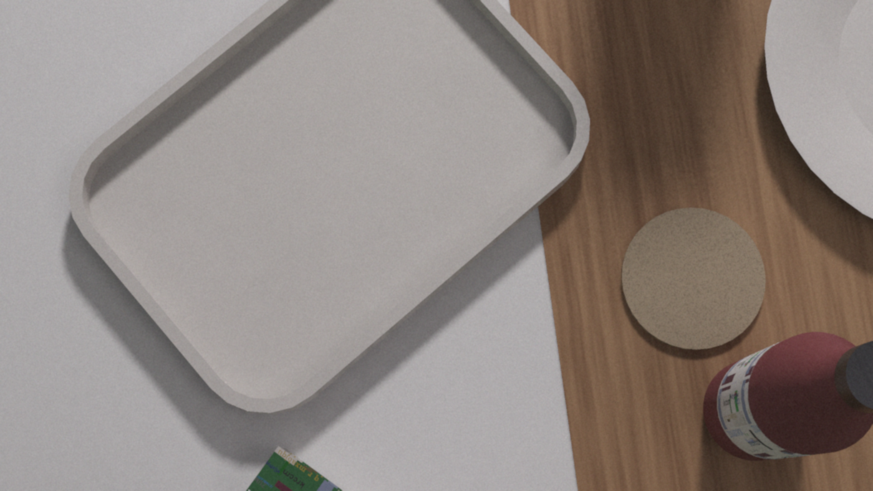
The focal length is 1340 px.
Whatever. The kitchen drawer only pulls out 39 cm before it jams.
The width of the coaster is 9 cm.
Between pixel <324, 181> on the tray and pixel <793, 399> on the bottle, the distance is 32 cm.
